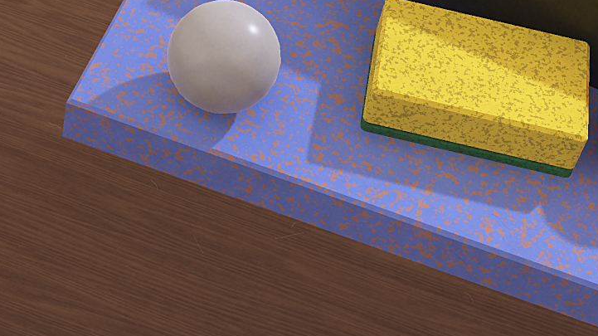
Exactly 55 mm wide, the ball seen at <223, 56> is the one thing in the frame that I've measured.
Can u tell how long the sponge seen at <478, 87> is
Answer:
112 mm
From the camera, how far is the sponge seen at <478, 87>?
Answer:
810 mm
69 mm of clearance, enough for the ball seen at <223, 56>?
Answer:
Yep
